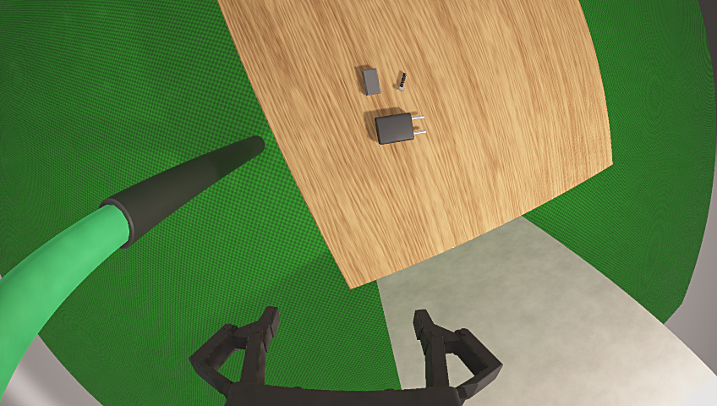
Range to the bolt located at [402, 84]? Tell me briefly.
Roughly 328 millimeters from the viewpoint.

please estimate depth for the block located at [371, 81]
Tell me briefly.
Somewhere near 319 millimeters.

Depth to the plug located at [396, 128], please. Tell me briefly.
It's roughly 334 millimeters from the lens.

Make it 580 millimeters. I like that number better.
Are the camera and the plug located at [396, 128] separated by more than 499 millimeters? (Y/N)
N.

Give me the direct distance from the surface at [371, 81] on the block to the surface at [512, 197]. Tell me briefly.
274 millimeters

